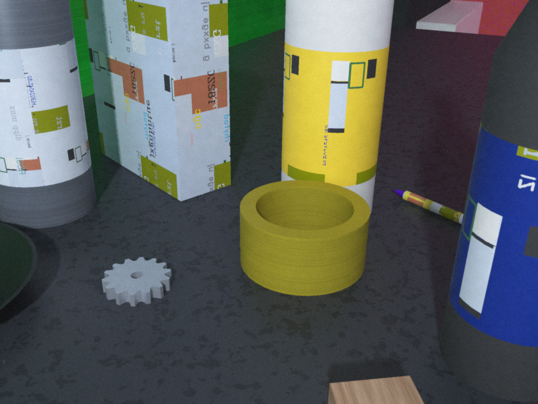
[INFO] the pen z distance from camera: 53.1 centimetres.
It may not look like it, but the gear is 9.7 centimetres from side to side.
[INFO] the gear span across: 9.7 centimetres.
